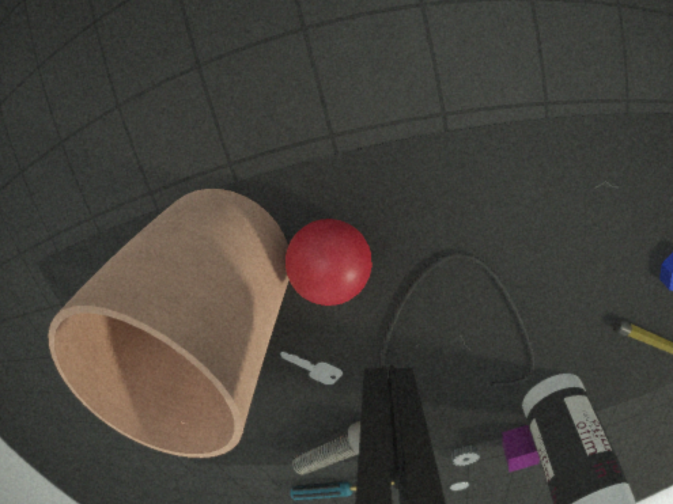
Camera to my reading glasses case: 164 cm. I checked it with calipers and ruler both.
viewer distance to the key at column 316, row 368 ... 24.1 cm.
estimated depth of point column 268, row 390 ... 26.2 cm.
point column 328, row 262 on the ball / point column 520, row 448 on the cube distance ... 25.6 cm.
